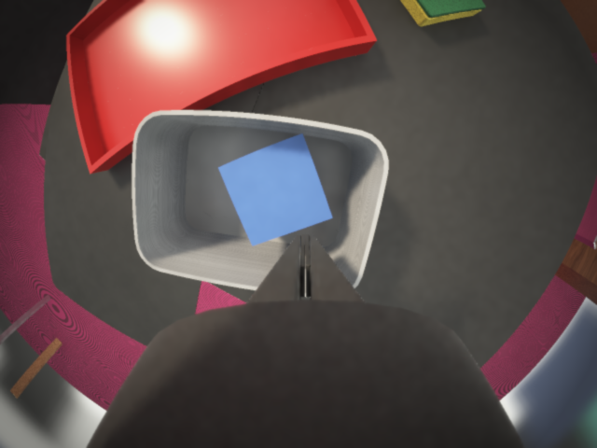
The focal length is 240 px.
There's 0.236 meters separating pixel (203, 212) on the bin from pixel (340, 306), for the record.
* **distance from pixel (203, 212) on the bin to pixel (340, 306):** 0.236 meters
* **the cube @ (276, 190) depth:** 0.17 meters
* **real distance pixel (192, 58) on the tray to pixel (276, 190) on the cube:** 0.18 meters
